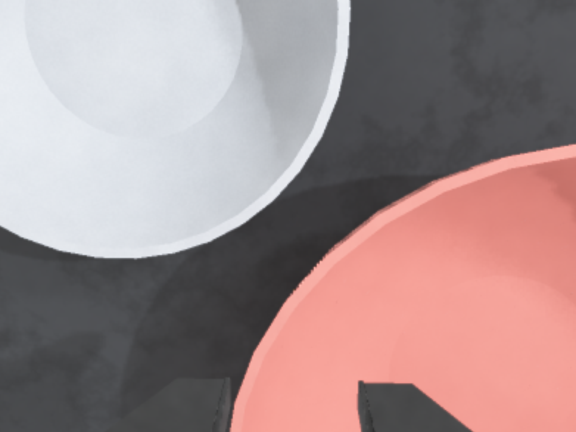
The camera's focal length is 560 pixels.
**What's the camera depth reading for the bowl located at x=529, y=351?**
I'd say 20.9 cm.

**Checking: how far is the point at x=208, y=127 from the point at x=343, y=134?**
I'd say 4.6 cm.

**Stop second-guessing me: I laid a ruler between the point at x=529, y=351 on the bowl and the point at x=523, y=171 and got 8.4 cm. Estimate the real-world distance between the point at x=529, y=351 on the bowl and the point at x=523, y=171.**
It comes to 8.4 cm.

